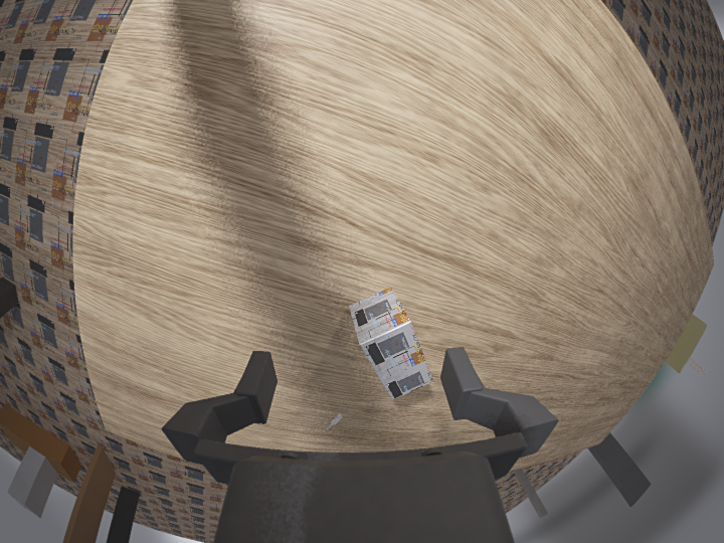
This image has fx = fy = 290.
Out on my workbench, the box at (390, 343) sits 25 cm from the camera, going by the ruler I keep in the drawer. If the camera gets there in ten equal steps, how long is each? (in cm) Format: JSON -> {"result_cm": 2.5}
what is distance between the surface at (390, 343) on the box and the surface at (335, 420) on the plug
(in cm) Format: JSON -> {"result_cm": 19.9}
